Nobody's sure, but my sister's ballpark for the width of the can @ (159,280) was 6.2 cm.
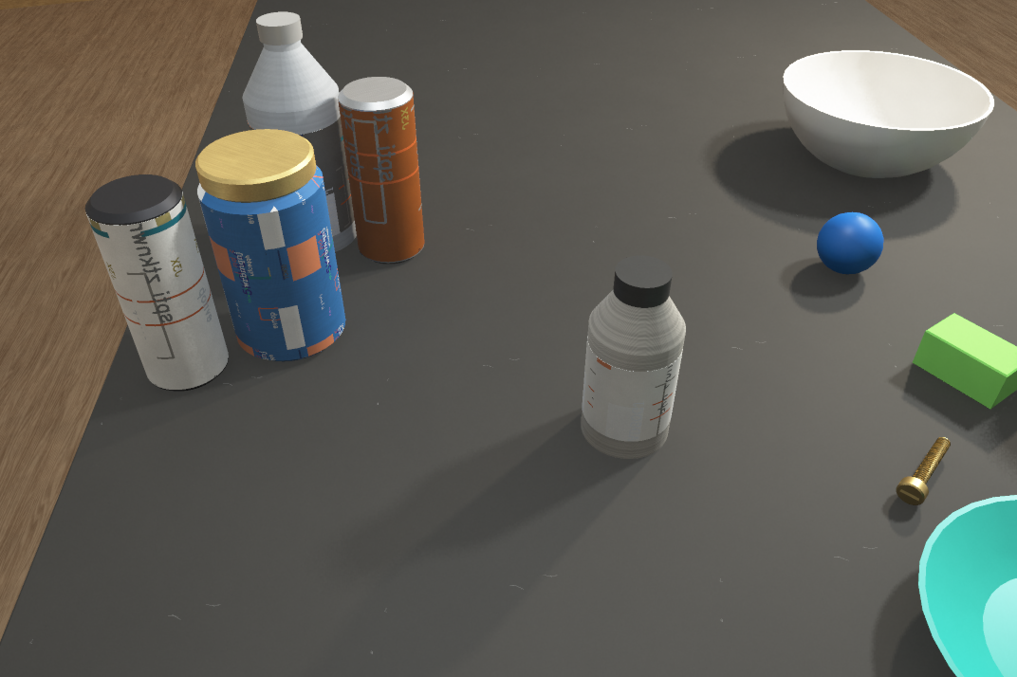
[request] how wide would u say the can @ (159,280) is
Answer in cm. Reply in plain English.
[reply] Something like 5.1 cm.
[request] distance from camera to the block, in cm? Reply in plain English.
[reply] The camera is 51.7 cm from the block.
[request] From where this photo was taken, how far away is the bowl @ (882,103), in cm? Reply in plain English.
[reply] Approximately 80.9 cm.
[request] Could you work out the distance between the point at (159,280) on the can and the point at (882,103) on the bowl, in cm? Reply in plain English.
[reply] 68.8 cm
